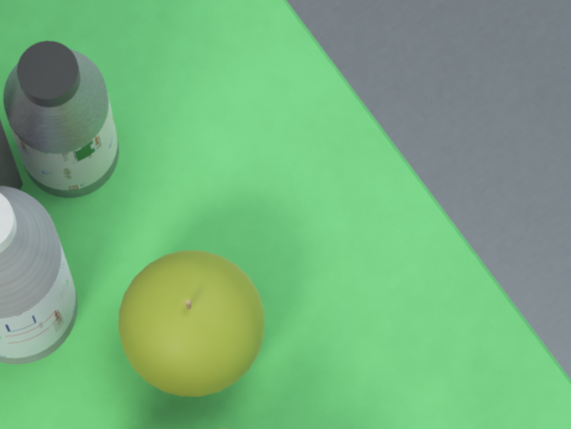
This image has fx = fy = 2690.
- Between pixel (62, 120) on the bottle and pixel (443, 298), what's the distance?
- 0.23m.
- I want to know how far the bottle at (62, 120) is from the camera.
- 1.33m.
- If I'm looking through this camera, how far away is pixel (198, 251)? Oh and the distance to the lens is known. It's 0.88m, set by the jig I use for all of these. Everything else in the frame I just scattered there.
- 0.88m.
